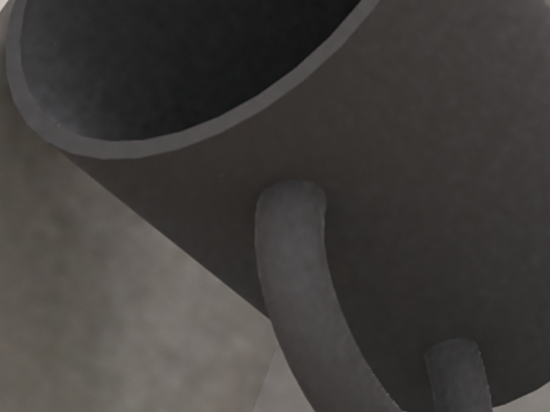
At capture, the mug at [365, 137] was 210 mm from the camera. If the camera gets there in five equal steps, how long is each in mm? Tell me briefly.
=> That comes to 42 mm.
